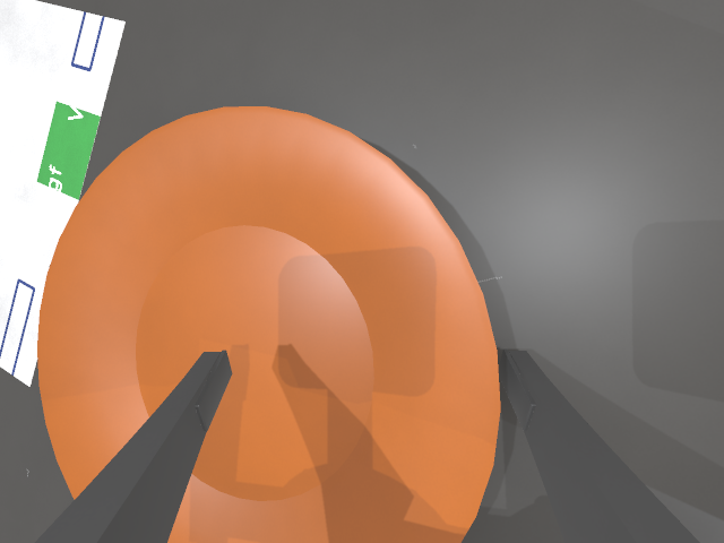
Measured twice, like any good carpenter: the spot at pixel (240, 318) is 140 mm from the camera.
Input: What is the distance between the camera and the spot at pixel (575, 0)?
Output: 109 mm.
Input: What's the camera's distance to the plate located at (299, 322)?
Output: That's 133 mm.
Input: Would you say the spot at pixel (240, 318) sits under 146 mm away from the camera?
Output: Yes.
